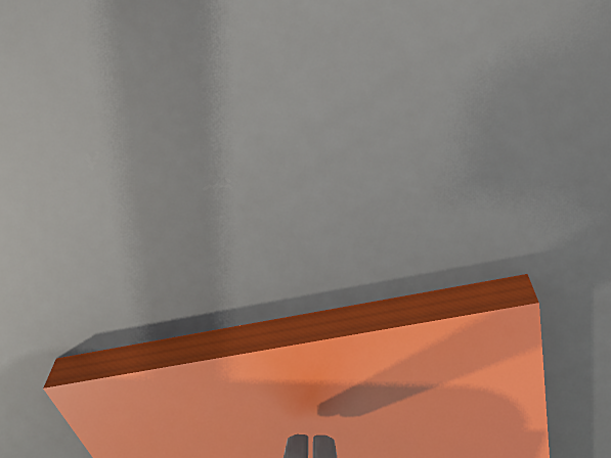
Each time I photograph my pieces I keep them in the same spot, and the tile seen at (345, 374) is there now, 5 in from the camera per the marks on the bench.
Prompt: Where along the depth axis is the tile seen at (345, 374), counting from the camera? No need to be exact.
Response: 5 in

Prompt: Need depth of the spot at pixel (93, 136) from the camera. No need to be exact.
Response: 4 in

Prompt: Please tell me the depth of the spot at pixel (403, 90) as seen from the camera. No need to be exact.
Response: 4 in

